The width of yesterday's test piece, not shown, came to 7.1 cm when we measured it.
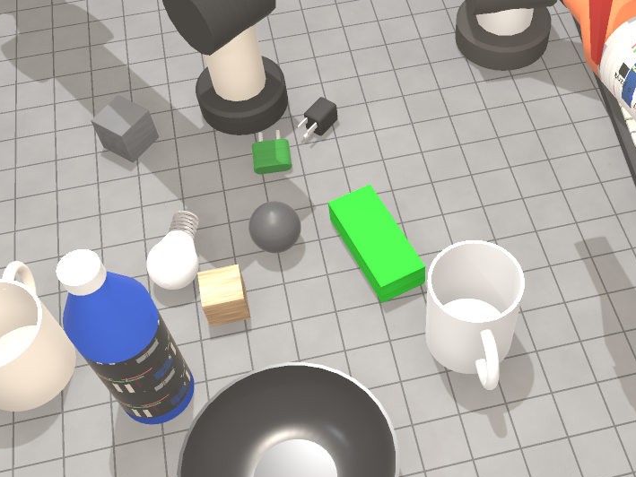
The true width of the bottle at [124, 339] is 6.4 cm.
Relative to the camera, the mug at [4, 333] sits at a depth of 76 cm.
